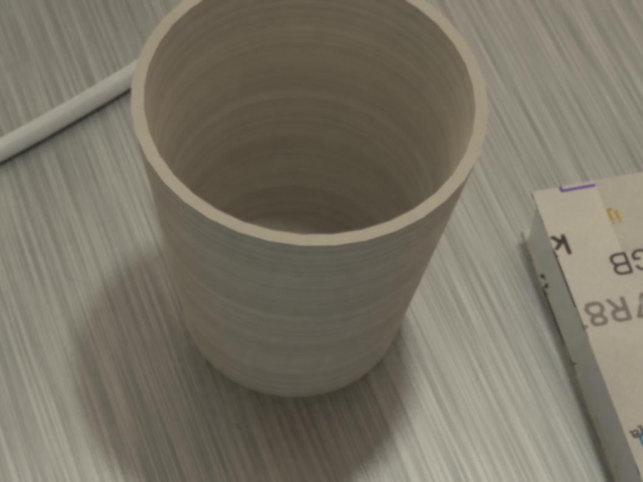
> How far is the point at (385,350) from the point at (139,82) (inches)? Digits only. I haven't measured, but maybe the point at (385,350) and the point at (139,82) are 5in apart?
4.3
